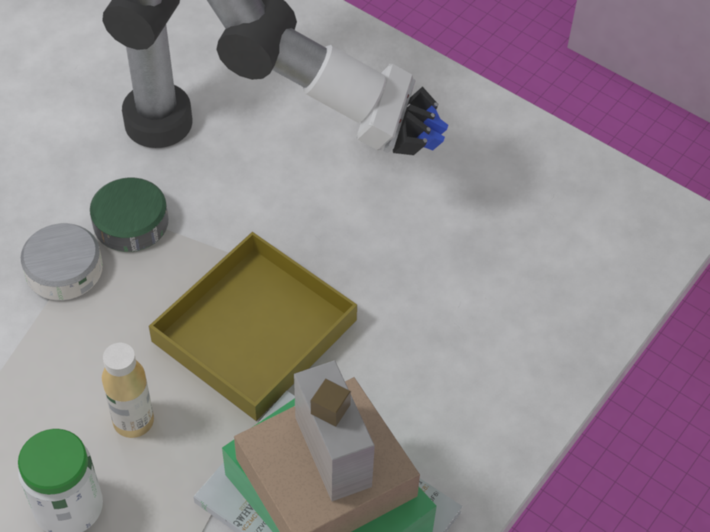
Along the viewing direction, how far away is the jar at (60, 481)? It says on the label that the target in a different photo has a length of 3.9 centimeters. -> 126.1 centimeters
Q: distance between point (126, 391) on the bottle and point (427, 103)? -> 44.6 centimeters
